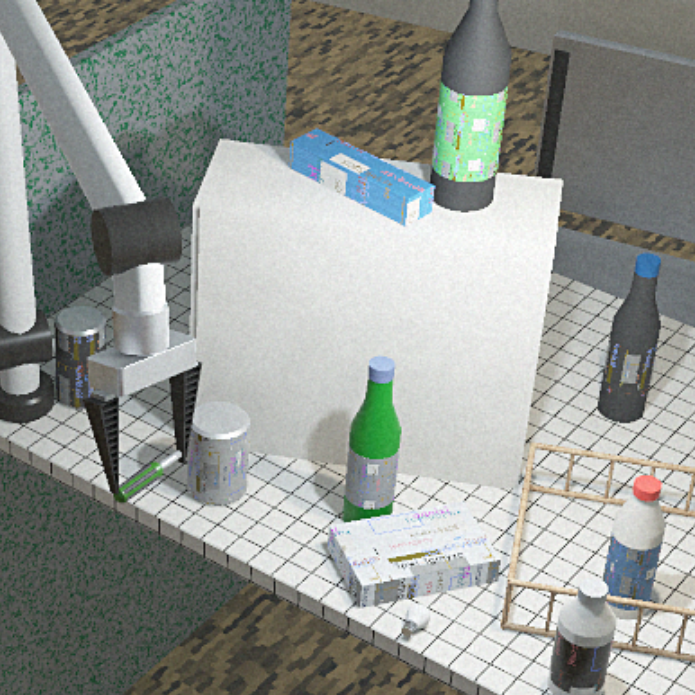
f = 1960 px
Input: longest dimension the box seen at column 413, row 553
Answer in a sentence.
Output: The true length of the box seen at column 413, row 553, not its pixel size, is 0.18 m.
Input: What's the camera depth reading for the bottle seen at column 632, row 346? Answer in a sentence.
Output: The z-distance from the camera to the bottle seen at column 632, row 346 is 2.47 m.
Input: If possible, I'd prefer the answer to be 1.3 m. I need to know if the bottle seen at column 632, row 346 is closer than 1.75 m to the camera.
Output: No.
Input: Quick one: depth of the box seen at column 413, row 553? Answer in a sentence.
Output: The z-distance from the camera to the box seen at column 413, row 553 is 2.28 m.
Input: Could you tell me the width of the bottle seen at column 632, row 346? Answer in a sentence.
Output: The bottle seen at column 632, row 346 measures 0.06 m across.
